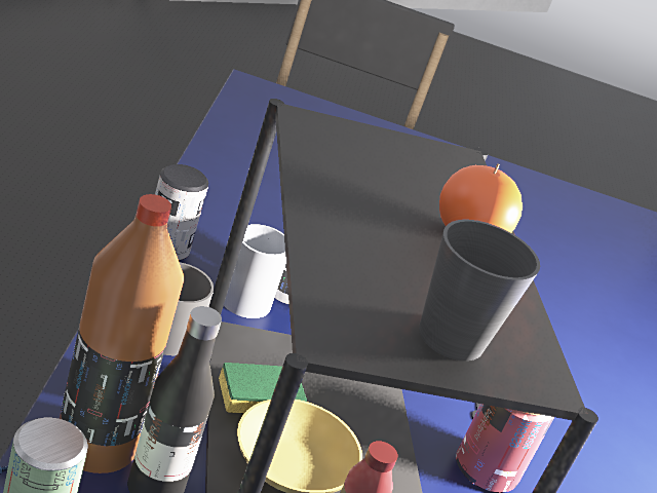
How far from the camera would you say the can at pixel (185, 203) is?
about 1.407 m
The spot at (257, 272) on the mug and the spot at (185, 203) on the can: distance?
about 0.139 m
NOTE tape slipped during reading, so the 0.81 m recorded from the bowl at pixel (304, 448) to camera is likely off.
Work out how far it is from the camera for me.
about 1.21 m
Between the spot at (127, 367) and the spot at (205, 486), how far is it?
about 0.183 m
